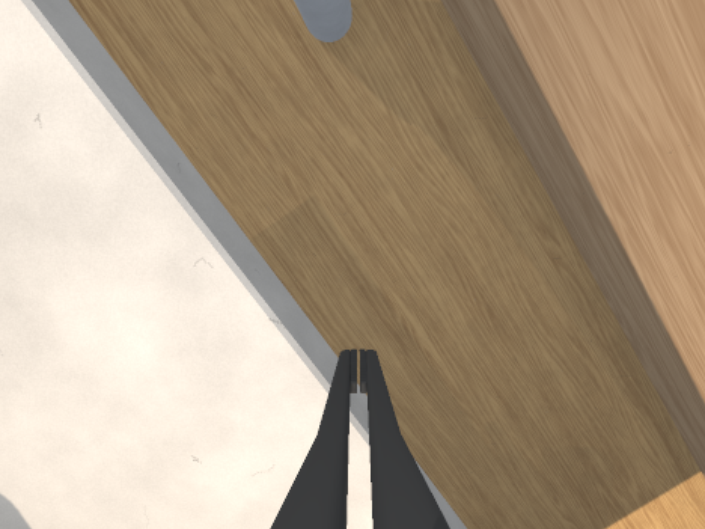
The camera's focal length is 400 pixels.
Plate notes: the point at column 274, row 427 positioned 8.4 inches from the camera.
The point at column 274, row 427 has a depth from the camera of 8.4 inches.
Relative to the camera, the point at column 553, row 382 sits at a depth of 47.6 inches.
